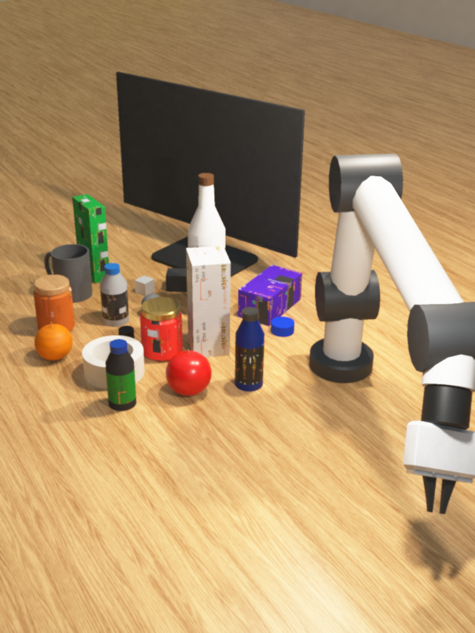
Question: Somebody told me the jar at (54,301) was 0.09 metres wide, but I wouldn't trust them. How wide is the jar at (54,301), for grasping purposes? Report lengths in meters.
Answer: Close to 0.07 metres.

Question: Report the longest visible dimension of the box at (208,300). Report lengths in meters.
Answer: around 0.21 metres

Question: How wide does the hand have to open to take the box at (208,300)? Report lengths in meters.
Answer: My estimate is 0.08 metres.

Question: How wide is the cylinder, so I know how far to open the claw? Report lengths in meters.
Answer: roughly 0.05 metres

